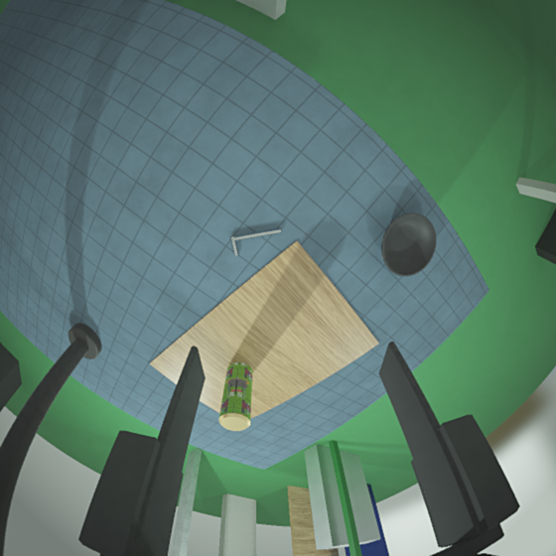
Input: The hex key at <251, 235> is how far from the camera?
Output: 372 mm
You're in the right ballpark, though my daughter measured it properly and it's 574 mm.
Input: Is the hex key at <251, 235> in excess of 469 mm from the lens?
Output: Yep
